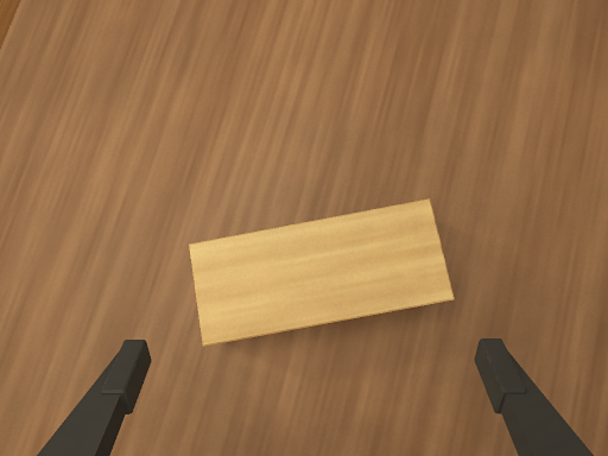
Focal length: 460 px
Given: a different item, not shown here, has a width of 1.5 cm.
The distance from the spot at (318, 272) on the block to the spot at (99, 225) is 9 cm.
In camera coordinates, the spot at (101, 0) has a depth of 19 cm.
